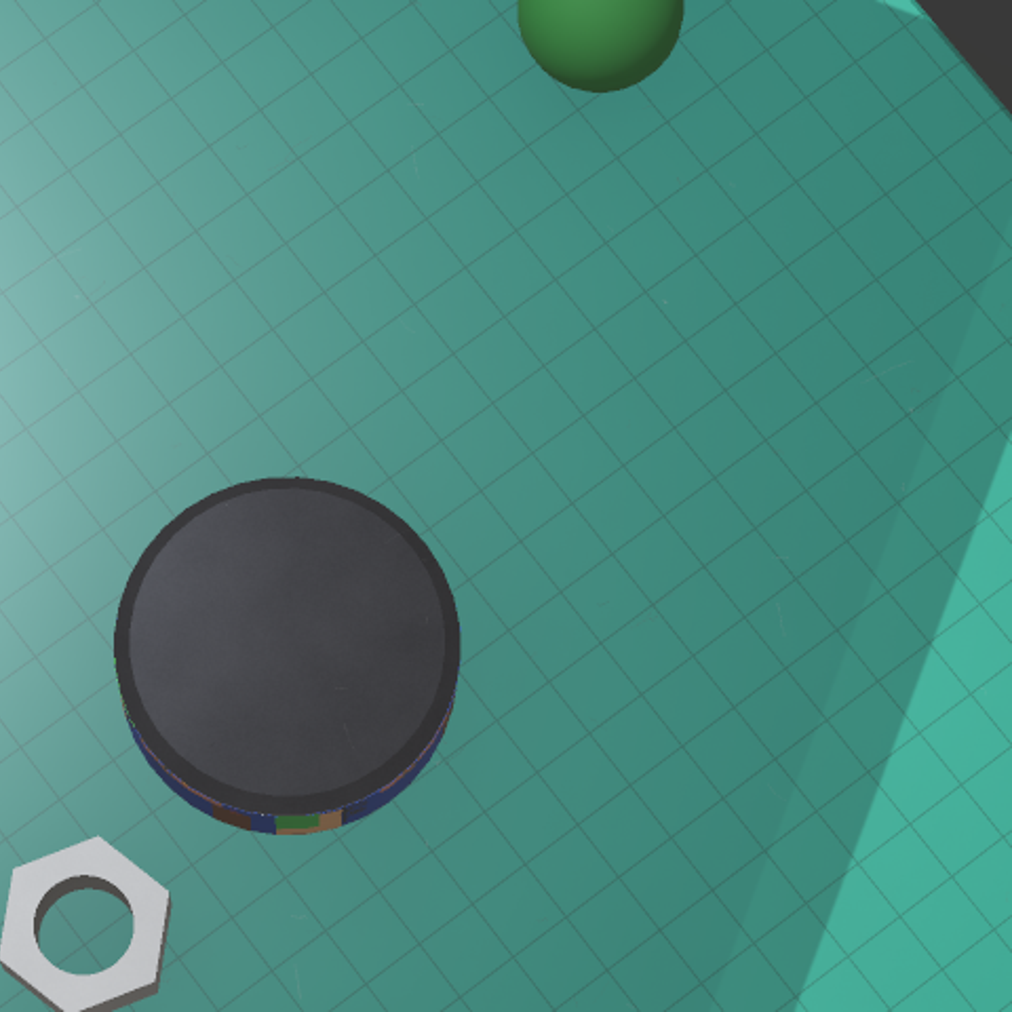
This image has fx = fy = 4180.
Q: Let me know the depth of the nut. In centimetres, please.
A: 101.8 cm.
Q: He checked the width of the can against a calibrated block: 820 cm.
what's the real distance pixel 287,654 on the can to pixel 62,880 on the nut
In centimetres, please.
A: 7.8 cm.
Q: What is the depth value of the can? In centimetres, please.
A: 101.7 cm.
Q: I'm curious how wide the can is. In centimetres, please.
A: Roughly 8.4 cm. The 820 cm figure must have the wrong number or unit.
